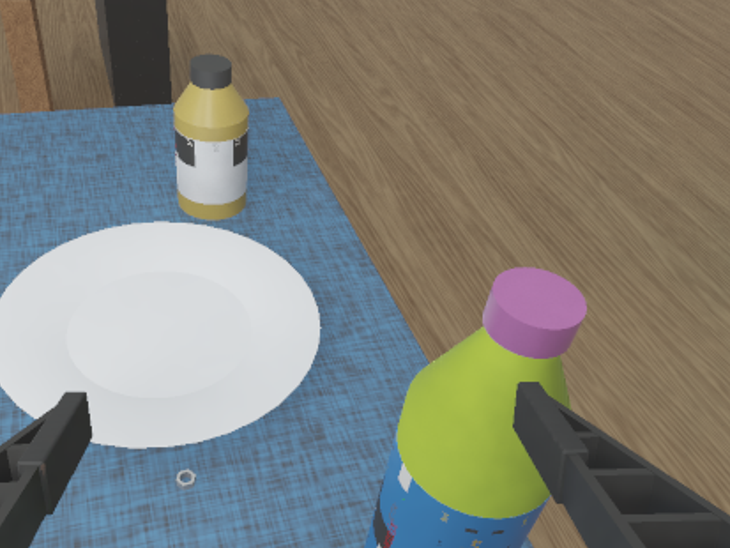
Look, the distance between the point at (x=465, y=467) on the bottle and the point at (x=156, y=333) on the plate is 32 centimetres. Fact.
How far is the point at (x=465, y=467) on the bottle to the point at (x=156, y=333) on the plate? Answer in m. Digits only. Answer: 0.32
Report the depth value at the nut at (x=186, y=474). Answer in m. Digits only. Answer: 0.441
